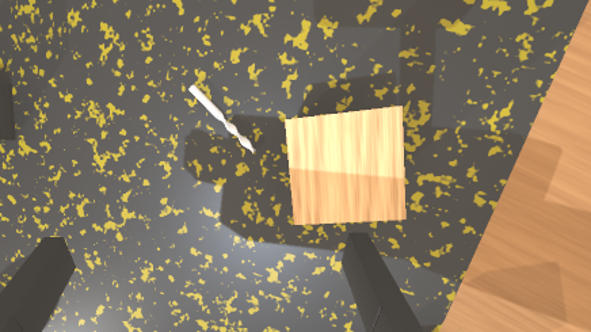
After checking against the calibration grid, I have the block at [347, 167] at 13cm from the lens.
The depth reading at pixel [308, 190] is 13cm.
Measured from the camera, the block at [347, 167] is 13cm away.
